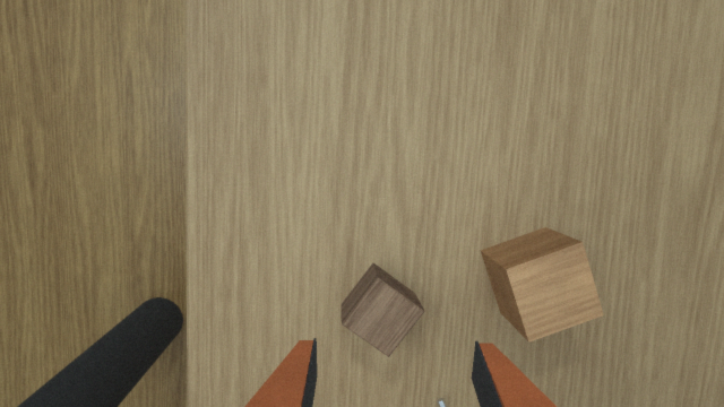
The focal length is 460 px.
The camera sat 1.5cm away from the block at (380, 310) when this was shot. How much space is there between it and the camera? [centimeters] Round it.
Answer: Roughly 24cm. The 1.5cm figure must have the wrong number or unit.
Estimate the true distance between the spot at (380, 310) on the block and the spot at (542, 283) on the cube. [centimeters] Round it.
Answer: 8cm
